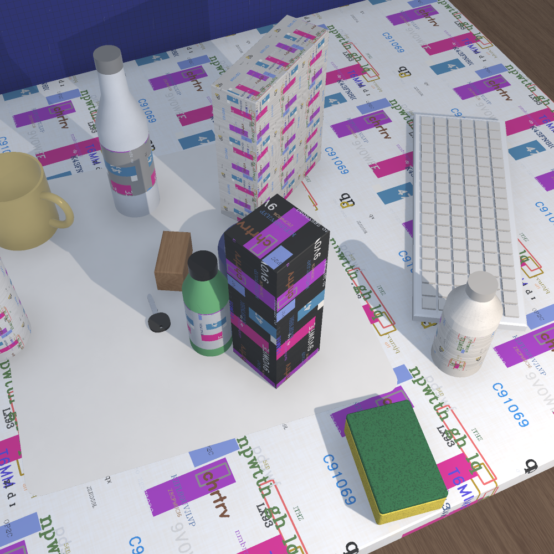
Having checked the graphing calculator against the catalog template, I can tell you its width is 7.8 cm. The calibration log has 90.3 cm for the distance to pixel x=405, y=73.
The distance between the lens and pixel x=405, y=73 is 90.3 cm.
